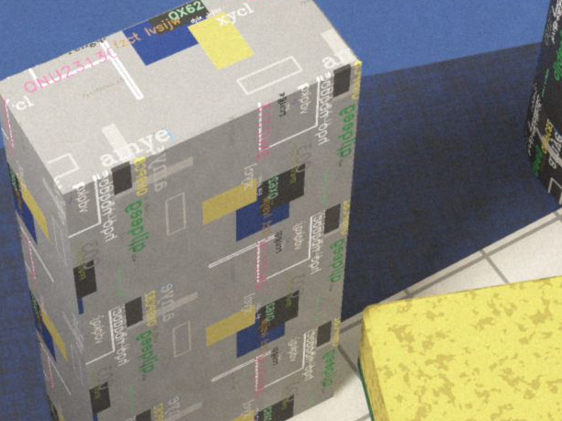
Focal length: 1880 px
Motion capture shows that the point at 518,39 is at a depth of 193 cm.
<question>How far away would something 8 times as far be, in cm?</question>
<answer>1544 centimeters</answer>
